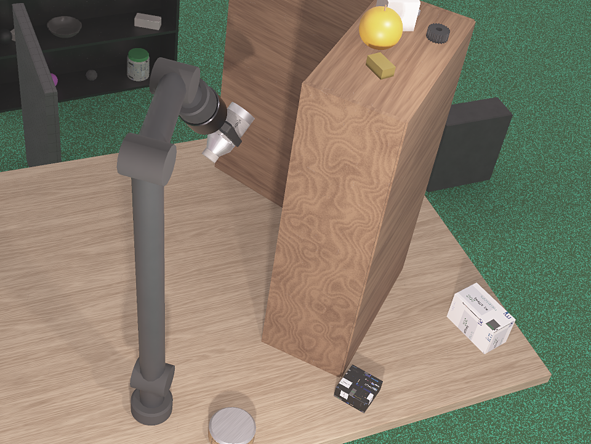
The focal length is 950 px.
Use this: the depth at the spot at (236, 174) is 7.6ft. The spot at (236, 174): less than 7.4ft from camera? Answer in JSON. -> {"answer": false}
